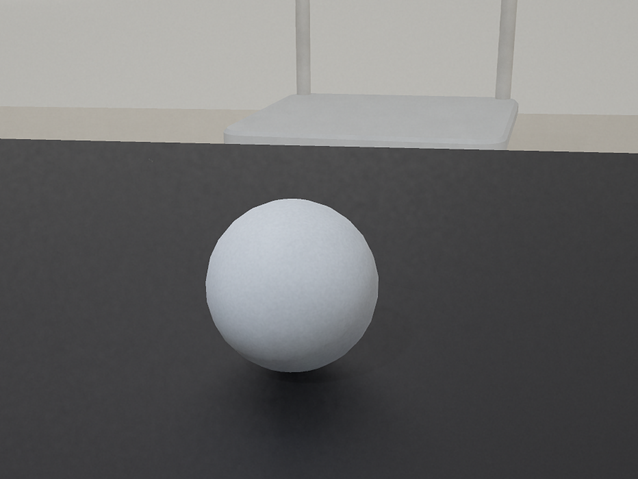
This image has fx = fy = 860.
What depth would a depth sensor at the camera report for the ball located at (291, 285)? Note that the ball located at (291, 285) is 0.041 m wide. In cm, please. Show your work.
Real size = 4.1 cm (your figure)
Edges: (231, 345), (353, 224)
Size in the image = sqrt((353 - 231)**2 + (345 - 224)**2) = 172 px
Depth = focal length * real size / size in the image = 860 * 4.1 / 172 = 20.5 cm
